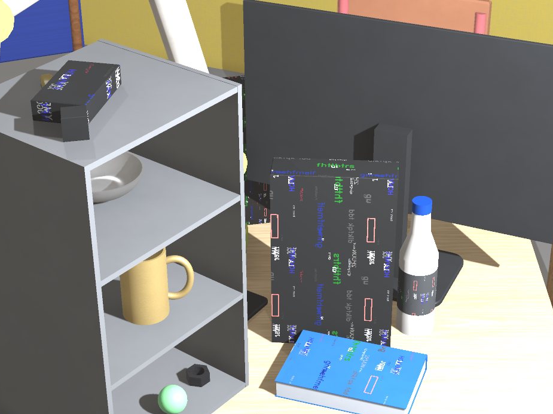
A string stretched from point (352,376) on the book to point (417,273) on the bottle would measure 0.2 m.
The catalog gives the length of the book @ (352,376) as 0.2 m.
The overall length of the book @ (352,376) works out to 0.2 m.
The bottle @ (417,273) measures 0.06 m across.
